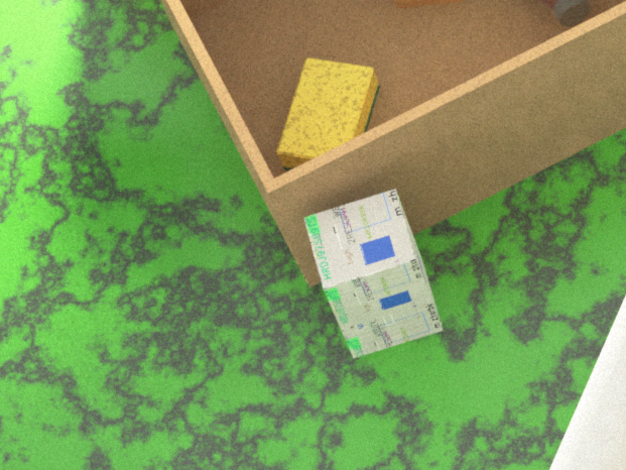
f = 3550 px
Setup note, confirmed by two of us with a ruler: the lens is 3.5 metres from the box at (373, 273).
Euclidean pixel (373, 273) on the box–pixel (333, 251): 0.05 metres
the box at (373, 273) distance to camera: 3.5 metres
